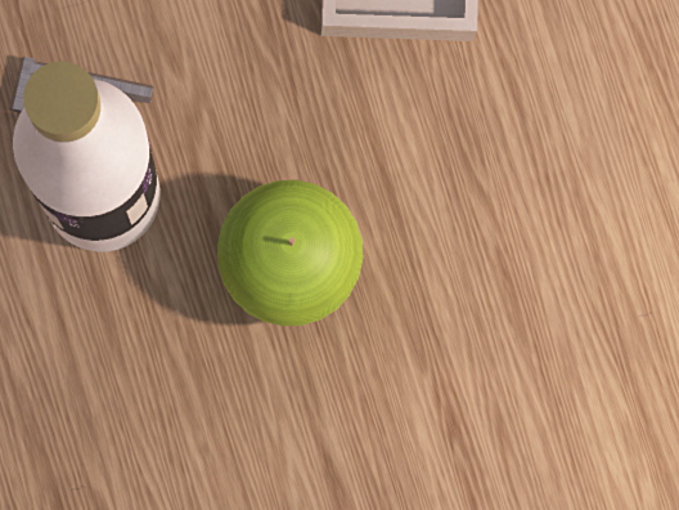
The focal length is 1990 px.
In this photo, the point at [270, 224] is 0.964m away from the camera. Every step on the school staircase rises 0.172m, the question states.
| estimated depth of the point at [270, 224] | 0.964m |
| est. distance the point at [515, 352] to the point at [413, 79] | 0.152m |
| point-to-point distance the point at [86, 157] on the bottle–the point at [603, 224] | 0.311m |
